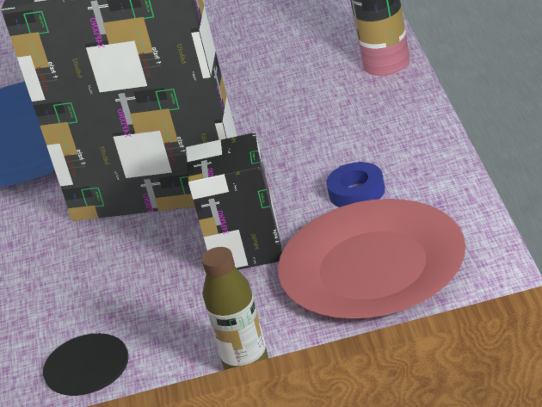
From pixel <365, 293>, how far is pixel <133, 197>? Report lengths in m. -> 0.34
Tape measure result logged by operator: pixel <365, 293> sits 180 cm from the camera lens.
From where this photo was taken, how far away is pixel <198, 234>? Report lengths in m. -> 1.96
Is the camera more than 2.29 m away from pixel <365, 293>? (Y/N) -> N
